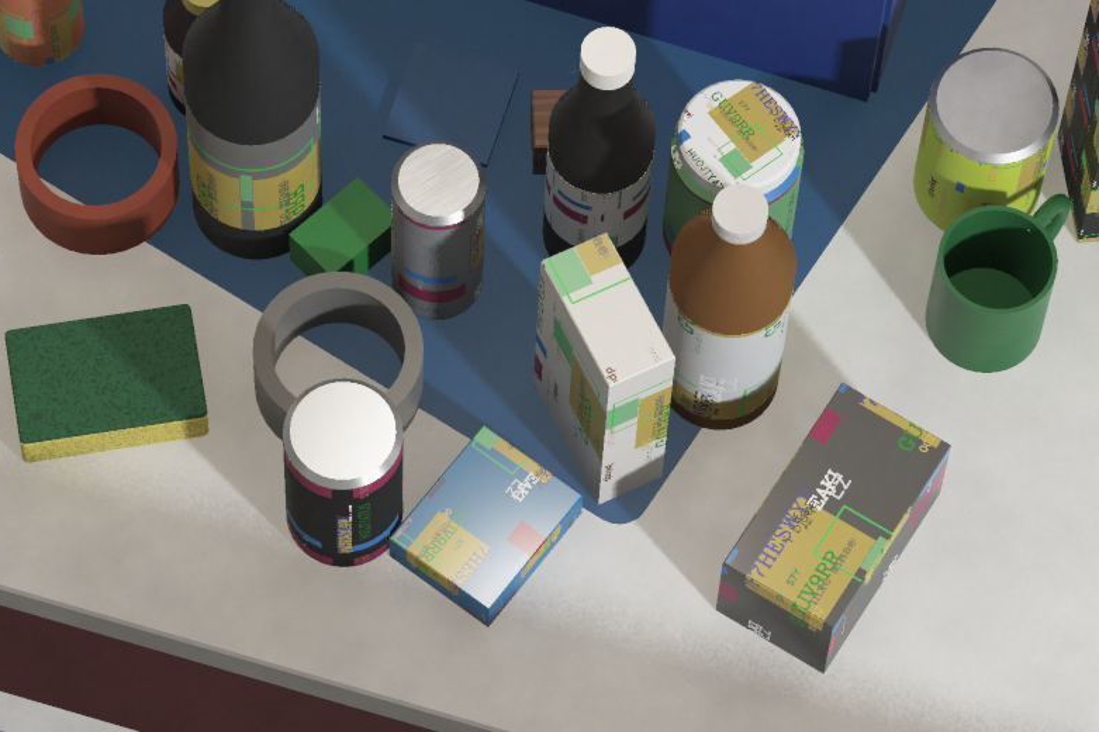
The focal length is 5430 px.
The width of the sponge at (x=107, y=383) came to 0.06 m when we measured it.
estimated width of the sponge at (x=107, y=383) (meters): 0.06
